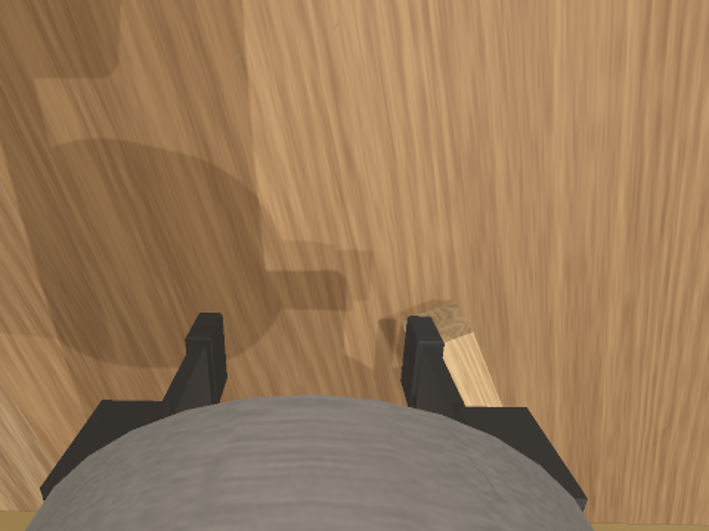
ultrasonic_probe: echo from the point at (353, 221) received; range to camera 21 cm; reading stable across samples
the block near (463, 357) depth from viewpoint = 20.9 cm
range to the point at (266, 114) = 18.7 cm
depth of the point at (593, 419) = 27 cm
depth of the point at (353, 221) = 21 cm
